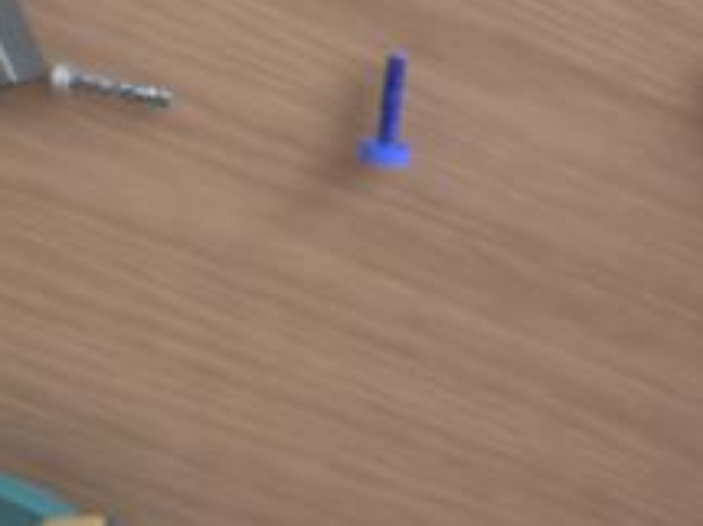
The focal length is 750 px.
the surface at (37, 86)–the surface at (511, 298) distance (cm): 20.4
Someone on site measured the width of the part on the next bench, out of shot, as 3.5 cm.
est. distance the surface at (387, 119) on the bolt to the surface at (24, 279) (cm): 16.2
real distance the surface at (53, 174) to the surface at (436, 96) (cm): 15.2
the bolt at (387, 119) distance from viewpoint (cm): 27.6
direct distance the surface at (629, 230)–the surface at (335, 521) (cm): 18.4
